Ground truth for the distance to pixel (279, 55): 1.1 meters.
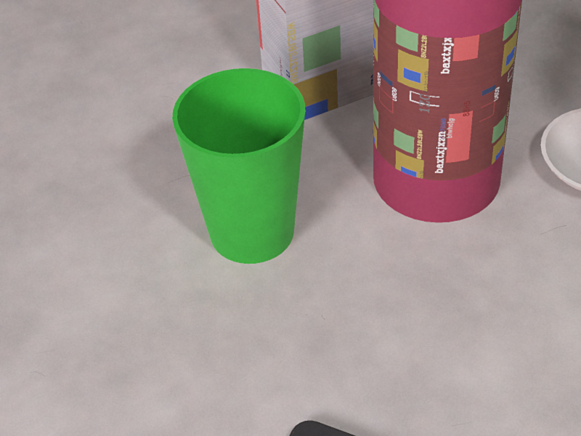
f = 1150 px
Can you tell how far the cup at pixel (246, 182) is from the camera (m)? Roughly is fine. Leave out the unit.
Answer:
0.93
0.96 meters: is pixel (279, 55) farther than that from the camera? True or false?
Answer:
true
